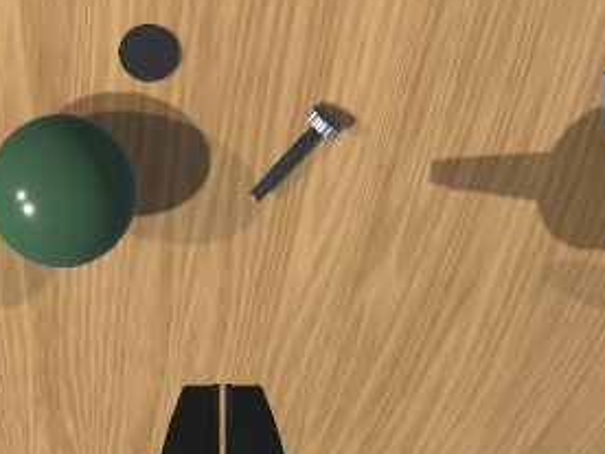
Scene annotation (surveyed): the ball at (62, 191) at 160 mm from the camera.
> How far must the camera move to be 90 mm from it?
70 mm.
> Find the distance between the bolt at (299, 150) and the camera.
195 mm.
